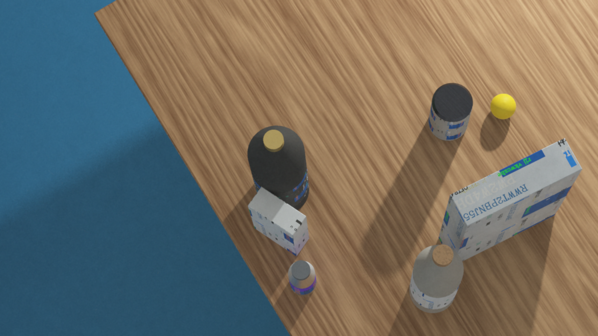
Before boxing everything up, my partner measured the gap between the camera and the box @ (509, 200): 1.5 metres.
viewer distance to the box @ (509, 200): 1.5 metres
